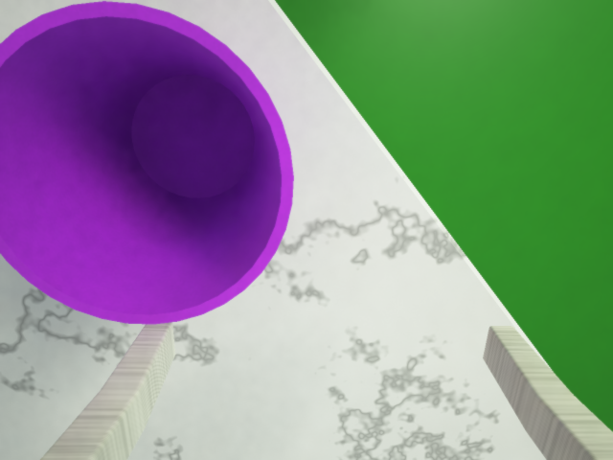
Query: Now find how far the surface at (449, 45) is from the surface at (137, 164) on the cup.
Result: Roughly 83.9 cm.
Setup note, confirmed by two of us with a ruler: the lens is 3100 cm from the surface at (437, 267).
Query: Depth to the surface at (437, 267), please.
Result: Roughly 21 cm. The 3100 cm figure must have the wrong number or unit.
